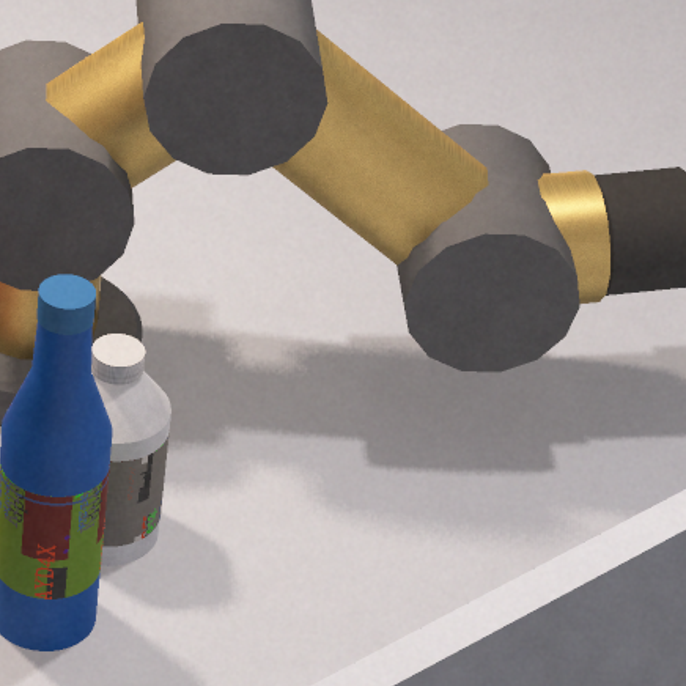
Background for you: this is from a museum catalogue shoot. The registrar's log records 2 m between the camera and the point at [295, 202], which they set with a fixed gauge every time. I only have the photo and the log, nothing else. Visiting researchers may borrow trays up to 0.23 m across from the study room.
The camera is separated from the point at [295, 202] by 2 m.
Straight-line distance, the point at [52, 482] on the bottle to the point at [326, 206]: 0.27 m.
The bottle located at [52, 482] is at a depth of 1.56 m.
